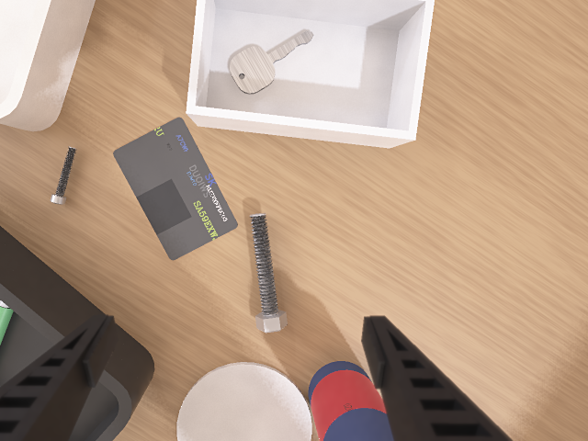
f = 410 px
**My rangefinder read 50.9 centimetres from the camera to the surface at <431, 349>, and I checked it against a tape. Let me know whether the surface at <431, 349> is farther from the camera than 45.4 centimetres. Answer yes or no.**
Yes.

